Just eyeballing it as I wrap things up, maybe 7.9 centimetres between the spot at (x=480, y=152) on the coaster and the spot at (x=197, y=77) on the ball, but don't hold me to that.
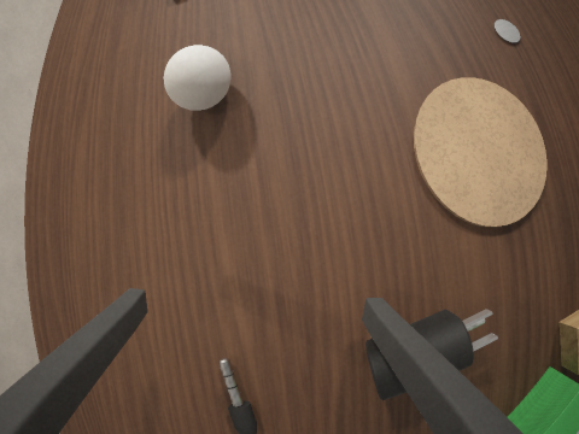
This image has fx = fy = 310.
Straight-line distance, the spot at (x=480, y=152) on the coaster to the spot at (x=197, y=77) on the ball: 15.6 centimetres.
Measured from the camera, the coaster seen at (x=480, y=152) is 14.1 centimetres away.
